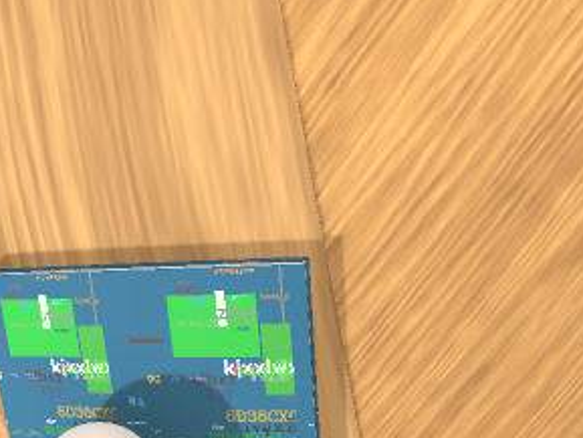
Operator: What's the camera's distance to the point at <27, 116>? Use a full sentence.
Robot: The depth of the point at <27, 116> is 11.5 in.
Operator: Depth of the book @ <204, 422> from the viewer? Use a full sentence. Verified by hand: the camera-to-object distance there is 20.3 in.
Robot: Seen from the camera, the book @ <204, 422> lies at a depth of 20.3 in.
